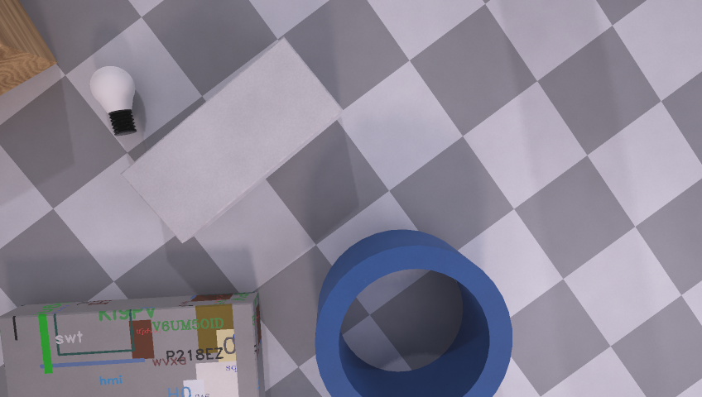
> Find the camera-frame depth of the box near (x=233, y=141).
22.8 cm
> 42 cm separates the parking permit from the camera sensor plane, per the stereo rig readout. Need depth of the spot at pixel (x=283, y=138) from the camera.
22.8 cm
